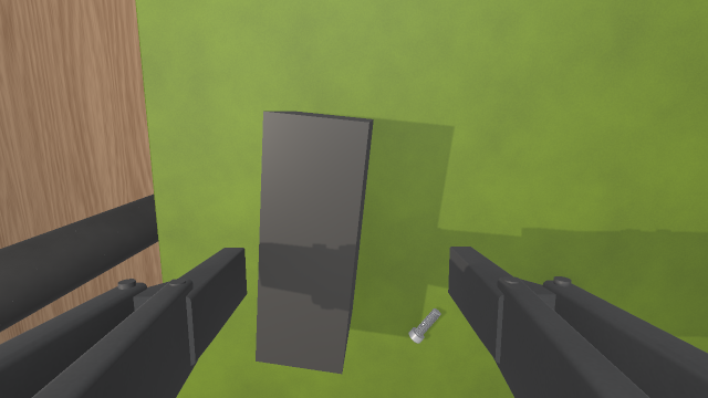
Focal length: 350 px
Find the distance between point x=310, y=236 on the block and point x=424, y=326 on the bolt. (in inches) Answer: approx. 4.4 in
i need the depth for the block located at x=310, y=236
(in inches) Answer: approx. 6.2 in
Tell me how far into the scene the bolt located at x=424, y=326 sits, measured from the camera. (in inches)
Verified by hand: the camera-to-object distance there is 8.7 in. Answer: 8.7 in
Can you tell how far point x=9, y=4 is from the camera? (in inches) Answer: approx. 39.3 in
